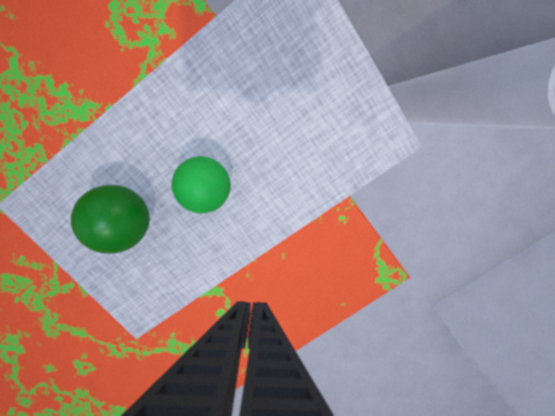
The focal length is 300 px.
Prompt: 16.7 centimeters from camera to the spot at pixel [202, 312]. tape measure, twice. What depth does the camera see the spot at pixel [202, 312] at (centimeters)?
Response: 16.7 centimeters

